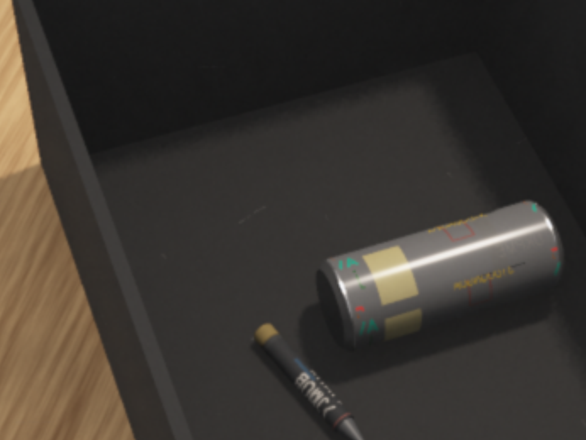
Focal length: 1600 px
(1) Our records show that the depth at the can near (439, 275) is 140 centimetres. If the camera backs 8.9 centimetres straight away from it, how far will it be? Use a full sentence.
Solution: That would be 148.9 centimetres.
